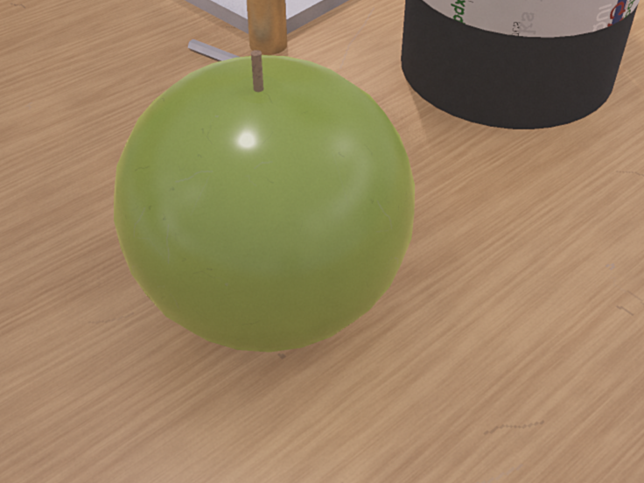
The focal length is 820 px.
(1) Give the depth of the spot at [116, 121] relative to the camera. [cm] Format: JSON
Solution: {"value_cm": 31.5}
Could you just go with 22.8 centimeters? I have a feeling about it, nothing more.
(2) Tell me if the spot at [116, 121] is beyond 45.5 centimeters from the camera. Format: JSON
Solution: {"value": false}
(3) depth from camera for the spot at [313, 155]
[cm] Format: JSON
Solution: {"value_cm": 19.1}
